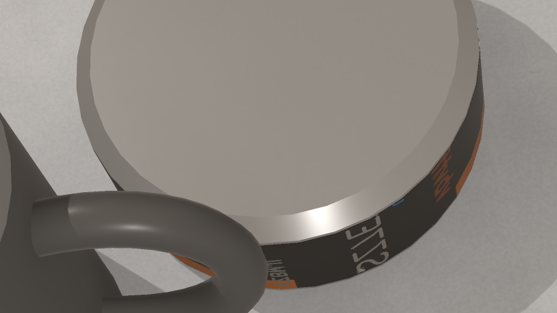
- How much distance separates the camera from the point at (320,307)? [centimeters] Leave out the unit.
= 35.2
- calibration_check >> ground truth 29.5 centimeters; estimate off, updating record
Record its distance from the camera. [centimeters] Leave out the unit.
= 29.5
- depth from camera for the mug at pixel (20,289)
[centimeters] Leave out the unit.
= 23.8
